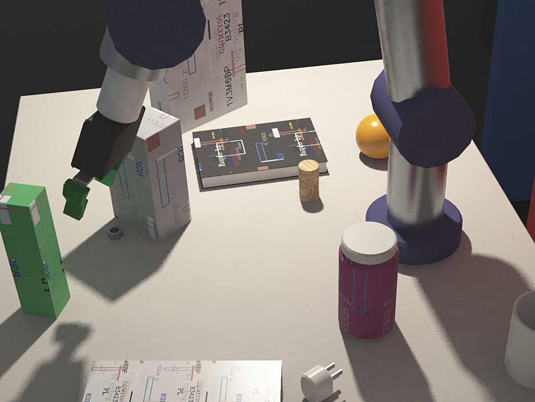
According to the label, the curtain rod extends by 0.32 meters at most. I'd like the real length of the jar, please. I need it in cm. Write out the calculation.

Depth ≈ 103.1 cm
Endpoints: (366, 338), (369, 221)
Apparent size = √((369 - 366)² + (338 - 221)²) = 117 px
Focal length ≈ 890 px
Physical size = depth · apparent size / focal length = 103.1 · 117 / 890 = 13.6 cm
